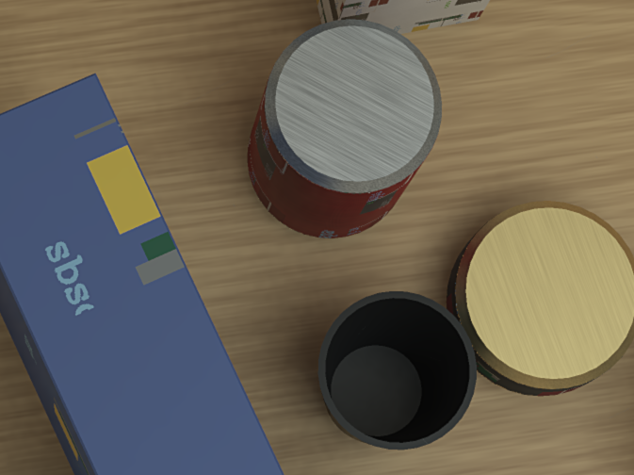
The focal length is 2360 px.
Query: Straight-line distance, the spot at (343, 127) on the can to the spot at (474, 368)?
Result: 0.117 m.
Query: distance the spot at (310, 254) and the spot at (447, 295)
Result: 0.065 m.
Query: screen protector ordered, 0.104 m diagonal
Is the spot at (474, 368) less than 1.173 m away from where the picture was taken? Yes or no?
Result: Yes.
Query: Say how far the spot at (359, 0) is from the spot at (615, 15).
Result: 0.151 m.
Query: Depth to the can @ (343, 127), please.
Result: 0.974 m.
